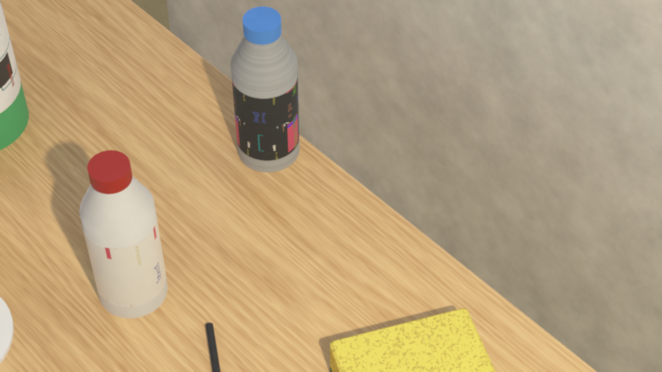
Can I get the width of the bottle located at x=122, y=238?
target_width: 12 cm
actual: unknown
5 cm.
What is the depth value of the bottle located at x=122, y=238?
90 cm.
